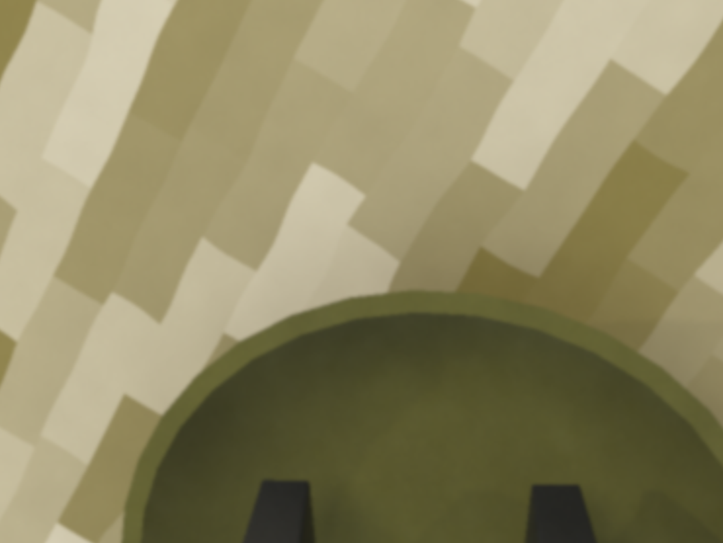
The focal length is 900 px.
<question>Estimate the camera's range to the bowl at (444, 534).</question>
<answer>14.1 centimetres</answer>
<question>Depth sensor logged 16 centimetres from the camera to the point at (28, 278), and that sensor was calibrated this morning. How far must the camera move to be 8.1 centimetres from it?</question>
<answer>7.9 centimetres</answer>
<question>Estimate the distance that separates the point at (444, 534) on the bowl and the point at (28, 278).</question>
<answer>8.5 centimetres</answer>
